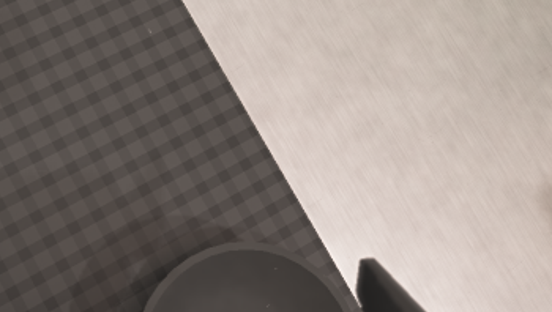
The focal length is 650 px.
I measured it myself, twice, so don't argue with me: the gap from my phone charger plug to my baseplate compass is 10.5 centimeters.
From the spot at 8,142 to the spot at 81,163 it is 3.1 centimeters.
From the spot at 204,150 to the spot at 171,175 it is 1.9 centimeters.
